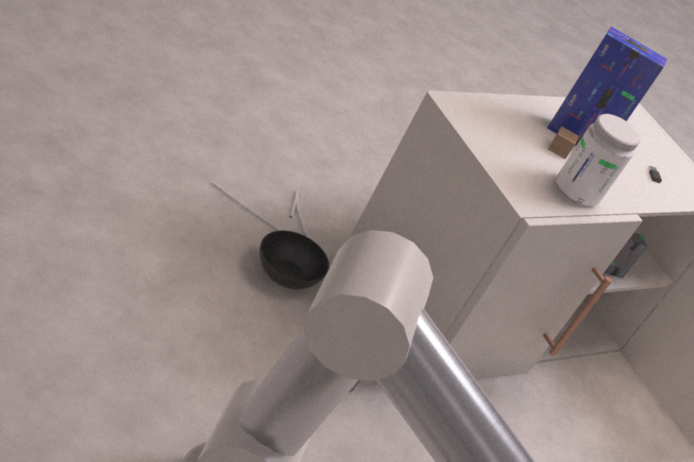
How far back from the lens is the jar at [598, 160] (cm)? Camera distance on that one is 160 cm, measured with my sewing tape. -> 160 cm.
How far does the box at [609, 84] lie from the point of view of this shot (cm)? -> The depth is 171.9 cm.
